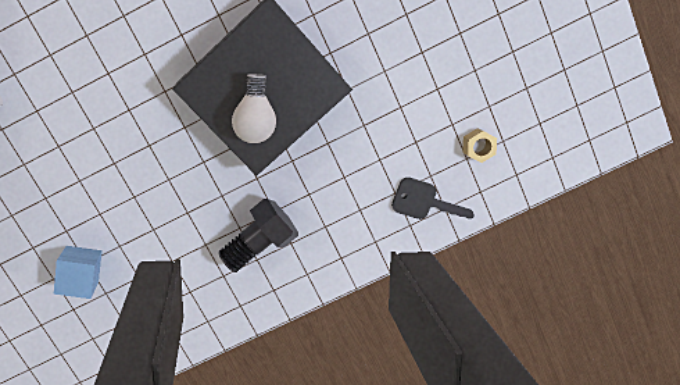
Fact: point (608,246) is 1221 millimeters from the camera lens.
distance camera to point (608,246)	1221 millimeters.
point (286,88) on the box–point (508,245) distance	929 millimeters.
